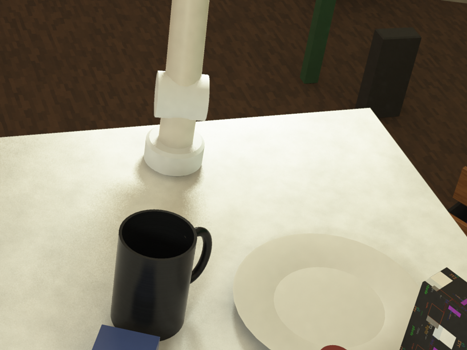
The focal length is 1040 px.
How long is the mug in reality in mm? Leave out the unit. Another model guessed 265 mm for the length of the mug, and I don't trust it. 126
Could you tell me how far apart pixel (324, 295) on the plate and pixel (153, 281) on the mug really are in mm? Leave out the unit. 230
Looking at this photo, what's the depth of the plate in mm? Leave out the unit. 1175
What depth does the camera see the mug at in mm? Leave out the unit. 1023
